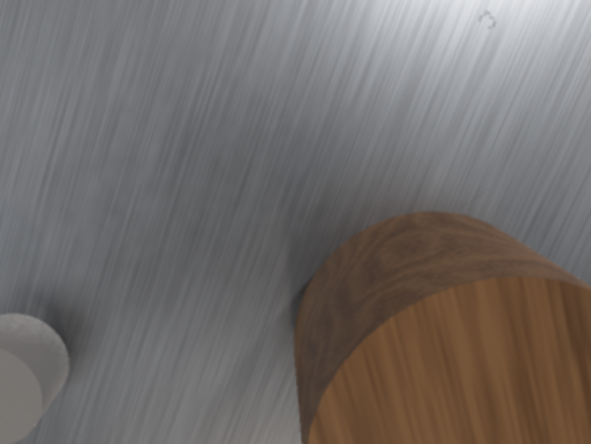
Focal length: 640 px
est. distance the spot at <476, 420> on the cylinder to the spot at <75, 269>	3.6 inches
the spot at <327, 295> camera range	4.9 inches
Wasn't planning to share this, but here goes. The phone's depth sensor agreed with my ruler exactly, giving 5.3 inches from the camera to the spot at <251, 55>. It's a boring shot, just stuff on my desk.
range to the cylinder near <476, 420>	3.8 inches
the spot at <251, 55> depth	5.3 inches
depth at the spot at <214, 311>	5.7 inches
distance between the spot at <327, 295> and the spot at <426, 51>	2.2 inches
